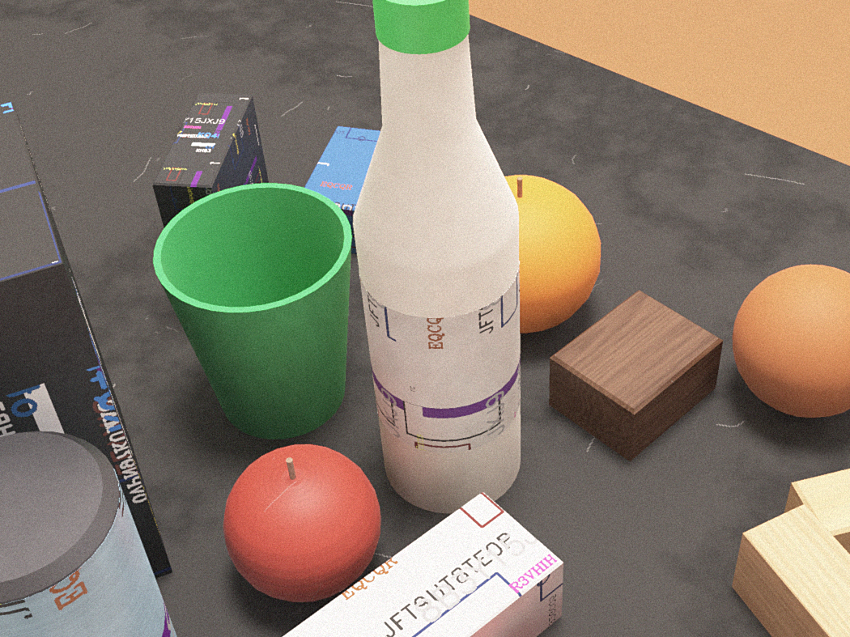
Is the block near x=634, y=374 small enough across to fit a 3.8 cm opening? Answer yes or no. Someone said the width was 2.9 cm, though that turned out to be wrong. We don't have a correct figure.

no

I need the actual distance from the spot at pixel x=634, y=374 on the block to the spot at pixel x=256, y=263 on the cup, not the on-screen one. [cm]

approx. 17.8 cm

